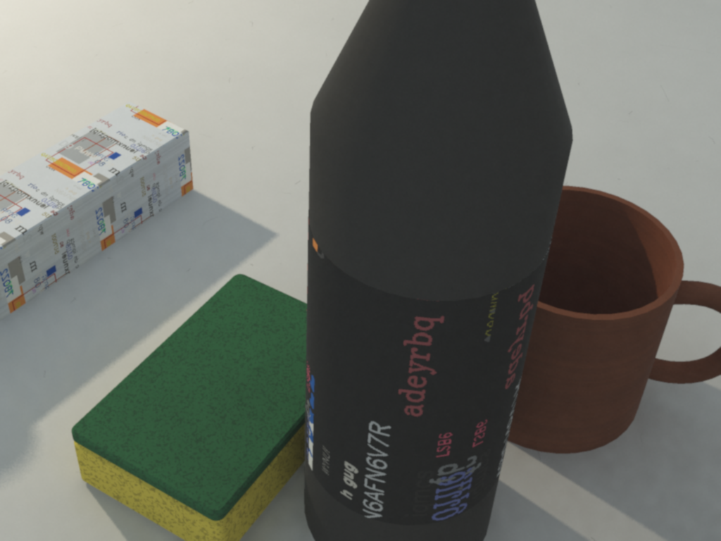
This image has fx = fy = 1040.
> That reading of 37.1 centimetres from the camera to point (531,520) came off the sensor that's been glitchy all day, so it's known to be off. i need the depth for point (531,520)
42.3 centimetres
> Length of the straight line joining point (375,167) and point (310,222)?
4.8 centimetres
